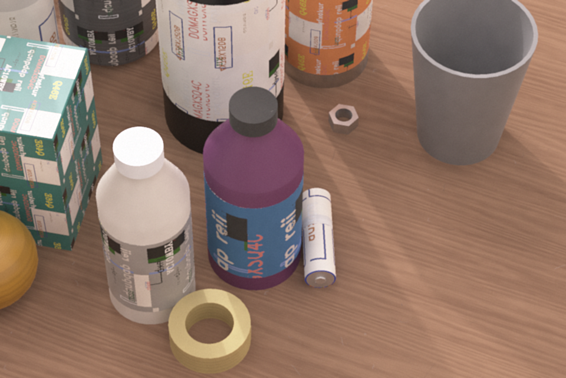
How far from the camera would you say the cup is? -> 109.9 centimeters
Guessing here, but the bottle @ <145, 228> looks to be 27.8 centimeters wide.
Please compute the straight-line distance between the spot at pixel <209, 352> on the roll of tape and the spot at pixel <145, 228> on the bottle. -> 10.1 centimeters
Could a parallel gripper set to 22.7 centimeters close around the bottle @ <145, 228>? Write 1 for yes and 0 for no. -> 1
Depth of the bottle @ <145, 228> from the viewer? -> 93.6 centimeters
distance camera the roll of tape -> 98.5 centimeters
